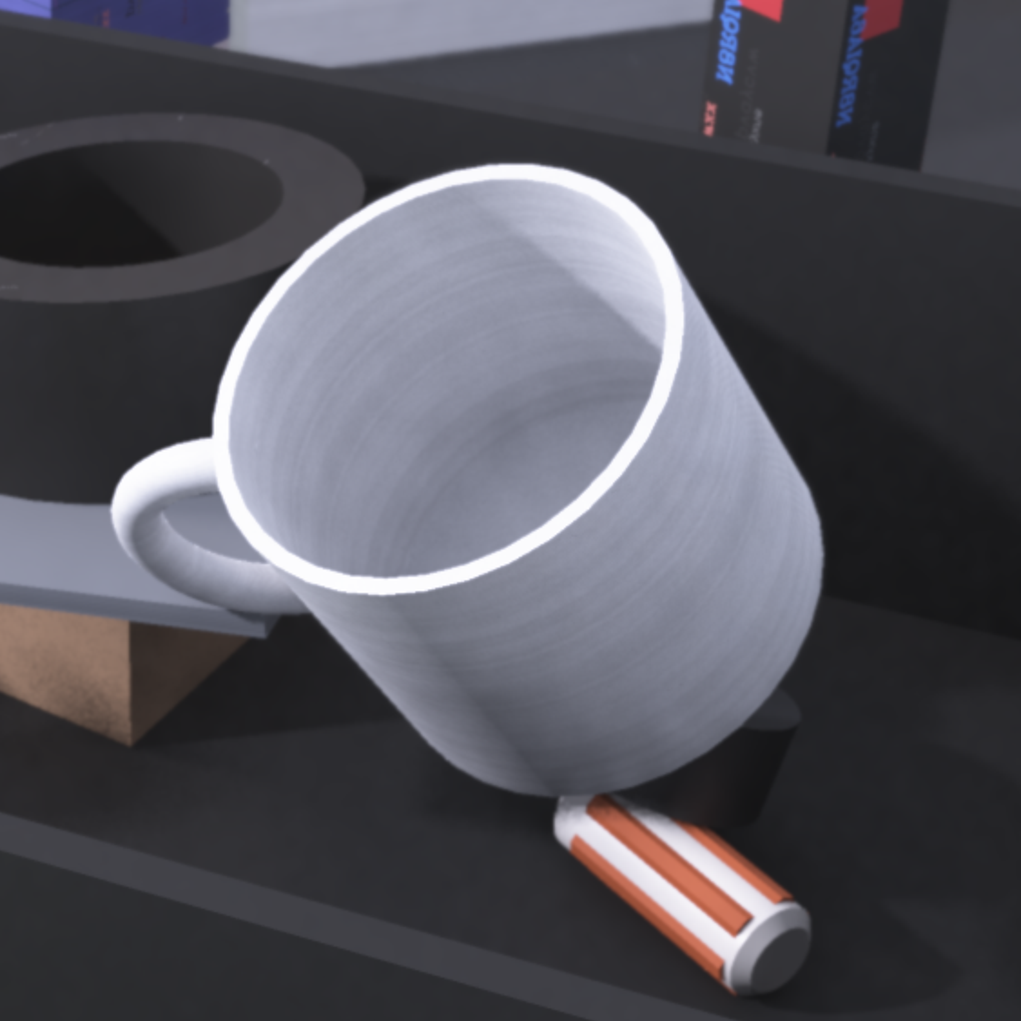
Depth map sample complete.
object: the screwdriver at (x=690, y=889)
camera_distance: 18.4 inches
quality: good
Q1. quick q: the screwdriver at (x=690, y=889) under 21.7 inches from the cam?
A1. yes

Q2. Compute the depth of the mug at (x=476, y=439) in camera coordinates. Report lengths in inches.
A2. approx. 17.6 inches

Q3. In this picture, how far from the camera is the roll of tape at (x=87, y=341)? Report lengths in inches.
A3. approx. 18.3 inches

